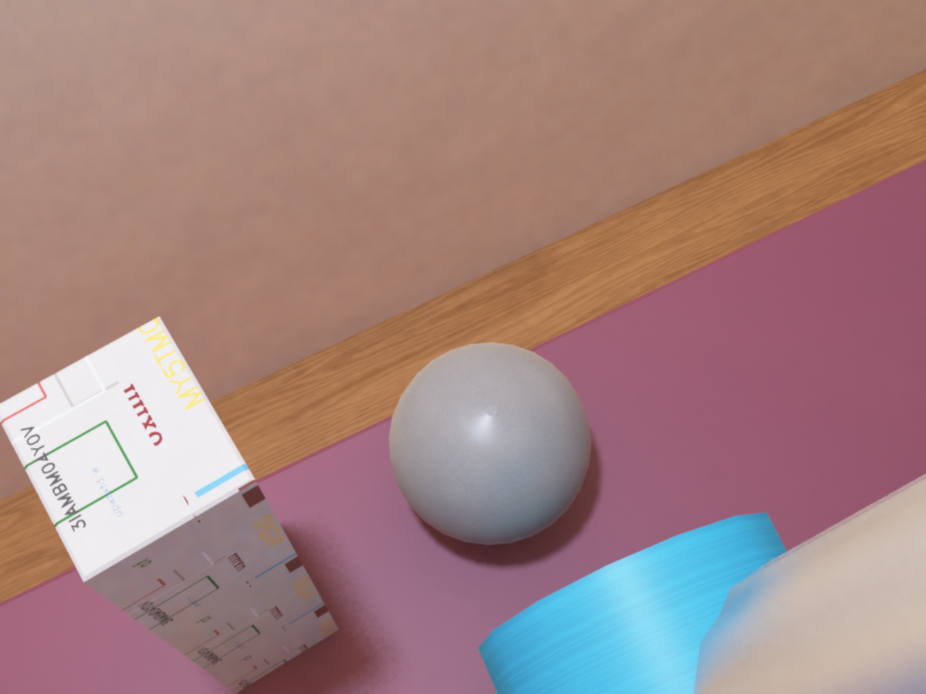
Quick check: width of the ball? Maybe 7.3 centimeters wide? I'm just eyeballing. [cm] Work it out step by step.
Depth ≈ 41.6 cm
Edge pixels: (389, 451), (589, 435)
Span in pixels = sqrt((589 - 389)^2 + (451 - 435)^2) = 201 px
Focal length ≈ 1300 px
True span = depth * span in pixels / focal length = 41.6 * 201 / 1300 = 6.4 cm
